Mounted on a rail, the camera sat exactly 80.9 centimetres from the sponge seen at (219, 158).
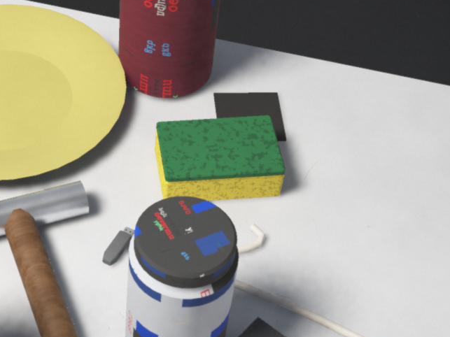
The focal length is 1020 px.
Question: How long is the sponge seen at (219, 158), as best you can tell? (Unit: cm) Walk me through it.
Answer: Distance from the camera ≈ 80.9 cm, as given
Endpoints: (157, 162), (280, 155)
Size in the image = √((280 − 157)² + (162 − 155)²) = 123 px
Actual size = distance from the camera × size in the image ÷ focal length = 80.9 × 123 ÷ 1020 = 9.8 cm
